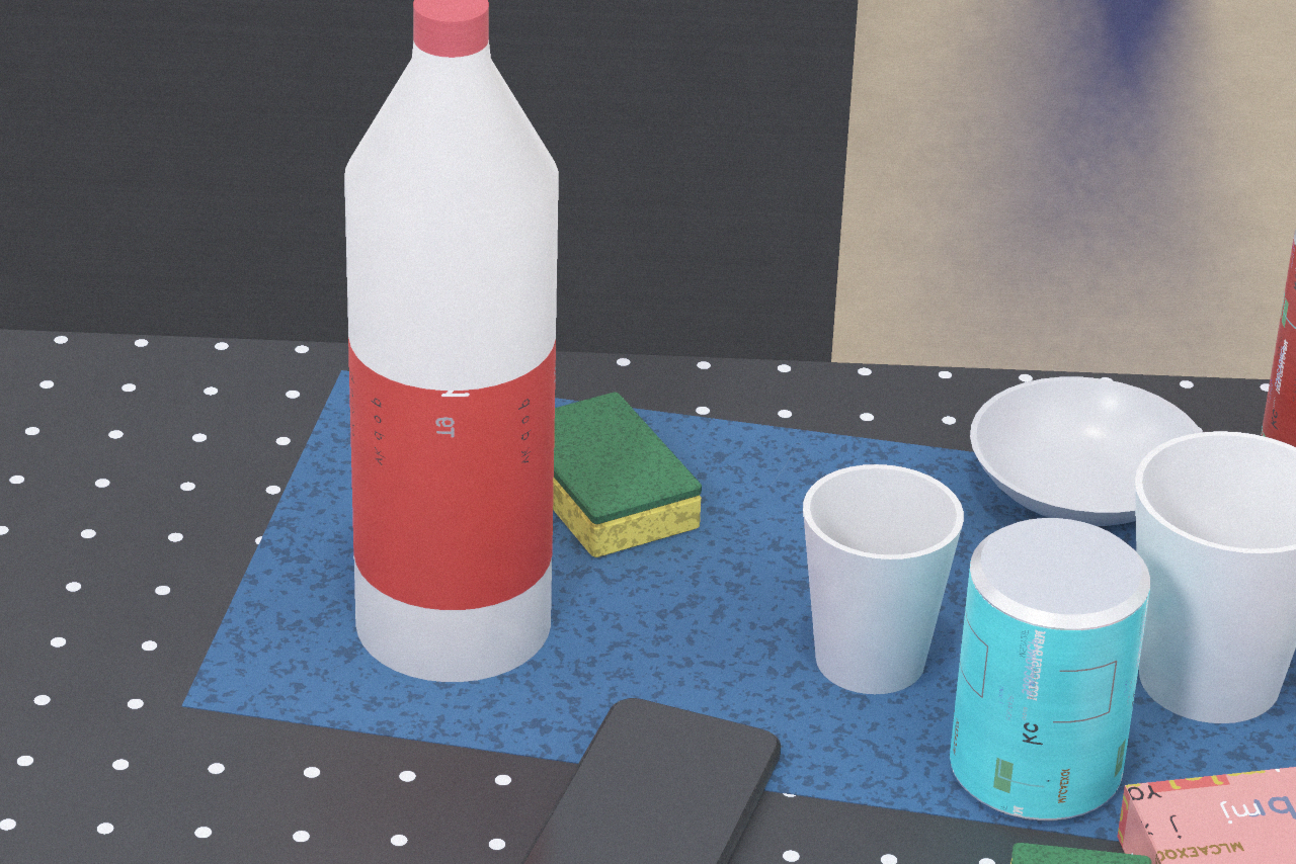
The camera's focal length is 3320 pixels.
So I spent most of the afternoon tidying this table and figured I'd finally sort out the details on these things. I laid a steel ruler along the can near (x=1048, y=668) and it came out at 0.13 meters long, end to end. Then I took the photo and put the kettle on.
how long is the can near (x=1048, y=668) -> 0.13 meters
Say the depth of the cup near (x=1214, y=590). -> Approximately 1.43 meters
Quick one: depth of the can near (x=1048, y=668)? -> Approximately 1.38 meters
